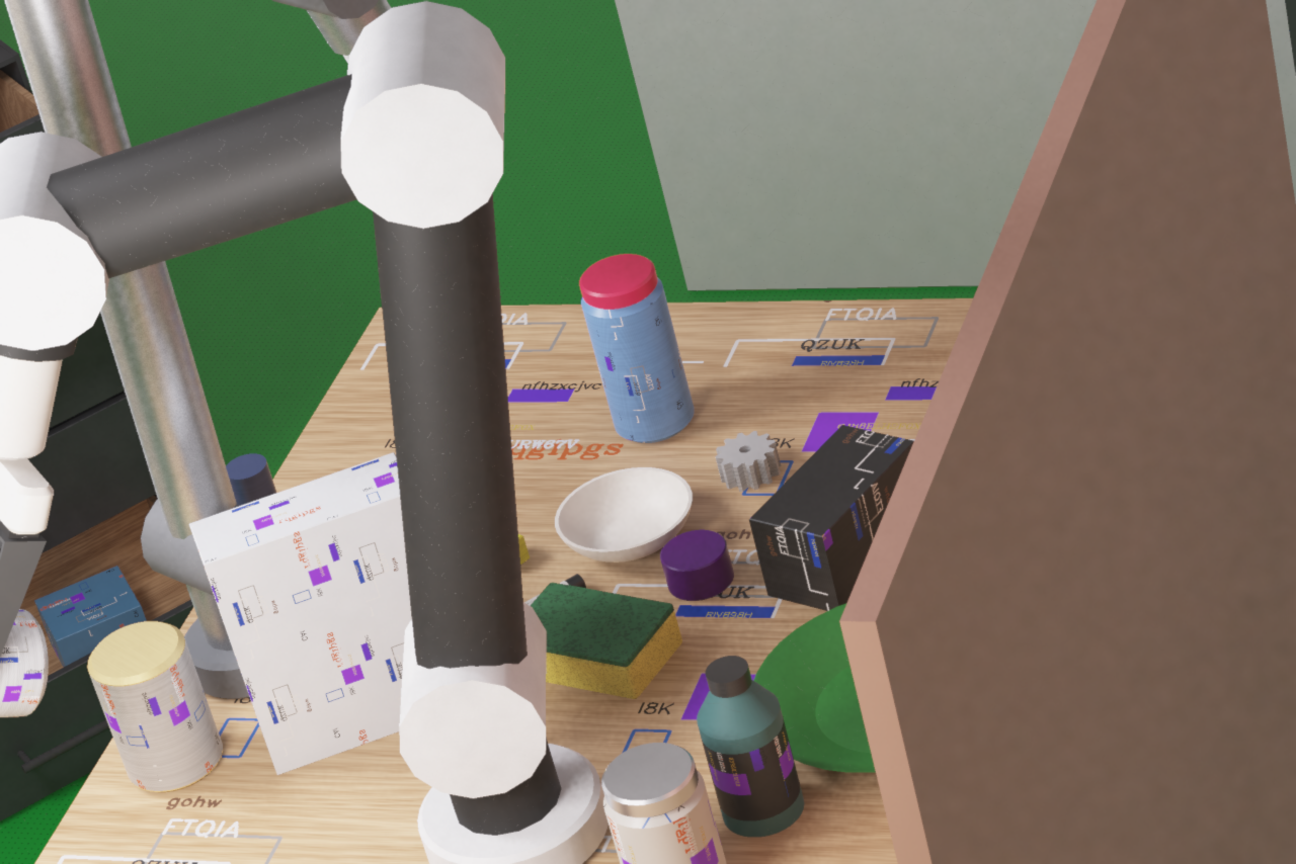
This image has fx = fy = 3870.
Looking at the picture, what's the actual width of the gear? 0.05 meters
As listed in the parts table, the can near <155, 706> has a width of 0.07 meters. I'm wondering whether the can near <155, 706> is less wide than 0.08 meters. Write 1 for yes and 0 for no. 1
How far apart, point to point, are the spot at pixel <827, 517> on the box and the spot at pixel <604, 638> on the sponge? 0.18 meters
